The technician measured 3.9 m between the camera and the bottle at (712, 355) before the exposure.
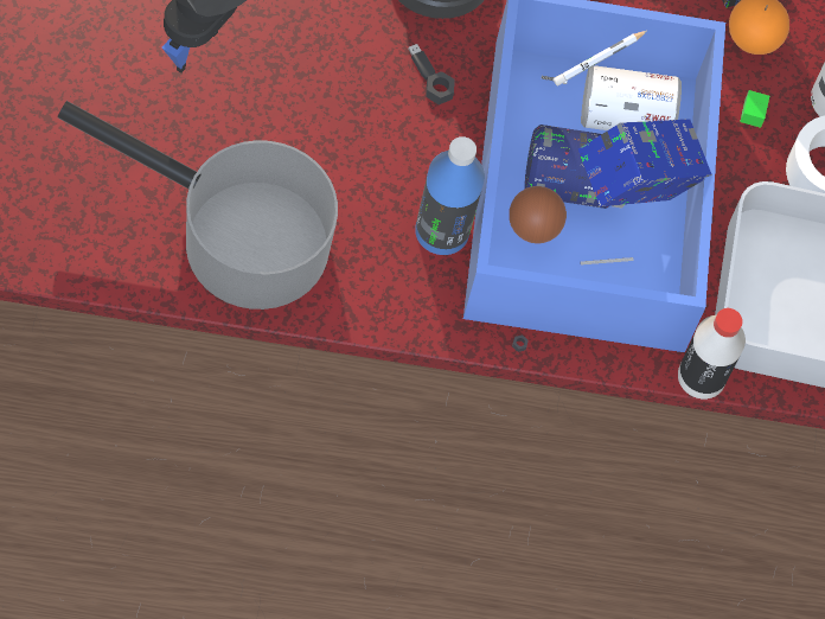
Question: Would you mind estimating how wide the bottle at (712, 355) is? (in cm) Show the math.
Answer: Depth = 390.0 cm, as given
Edge pixels: (691, 341), (735, 363)
Size in pixels = √((735 - 691)² + (363 - 341)²) = 49 px
Focal length ≈ 2690 px
Real size = depth × size in pixels / focal length = 390.0 × 49 / 2690 = 7.1 cm
